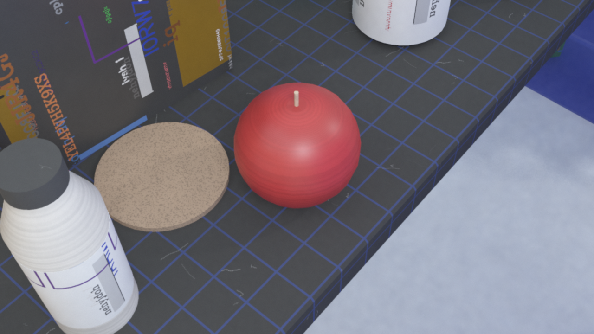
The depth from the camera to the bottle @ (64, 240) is 313mm.
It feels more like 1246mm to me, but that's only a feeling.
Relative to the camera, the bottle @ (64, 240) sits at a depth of 313mm.
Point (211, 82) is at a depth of 507mm.
